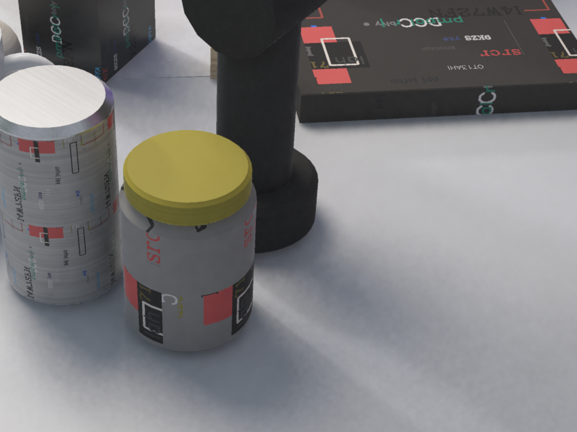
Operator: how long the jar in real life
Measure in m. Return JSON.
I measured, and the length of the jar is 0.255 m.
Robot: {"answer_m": 0.255}
